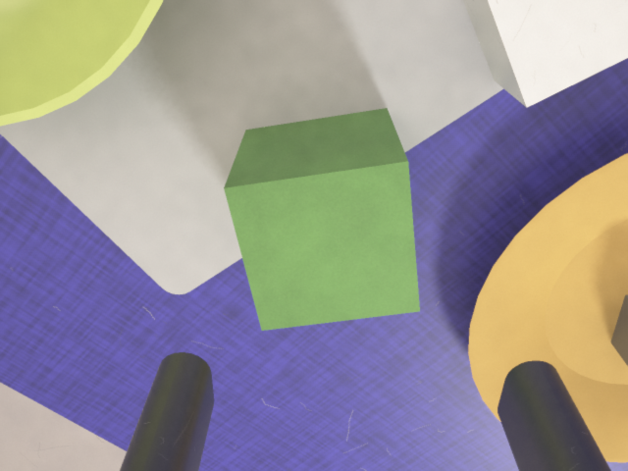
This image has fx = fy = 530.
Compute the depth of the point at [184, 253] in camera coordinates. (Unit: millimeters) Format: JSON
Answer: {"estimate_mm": 227}
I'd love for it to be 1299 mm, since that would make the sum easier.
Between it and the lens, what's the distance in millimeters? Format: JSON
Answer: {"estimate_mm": 227}
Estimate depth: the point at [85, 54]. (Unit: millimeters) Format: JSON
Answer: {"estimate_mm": 162}
